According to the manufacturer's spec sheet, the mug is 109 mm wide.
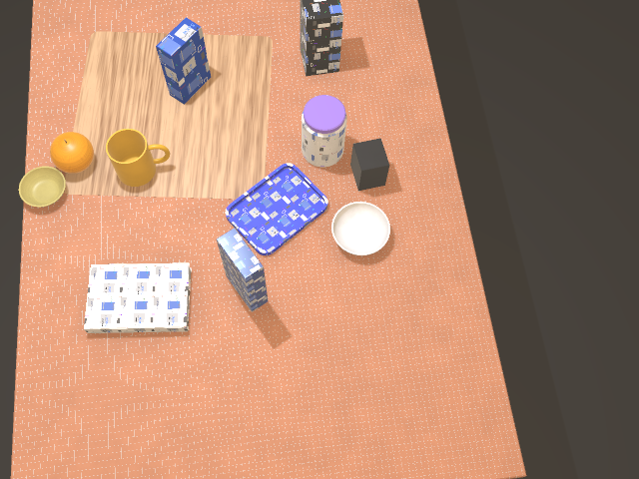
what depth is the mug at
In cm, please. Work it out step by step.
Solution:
True size ≈ 10.9 cm (your figure)
Edges: (110, 137), (154, 172)
Size in the image = sqrt((154 - 110)^2 + (172 - 137)^2) = 56 px
Focal length ≈ 710 px
Depth = focal length * true size / size in the image = 710 * 10.9 / 56 = 138.2 cm
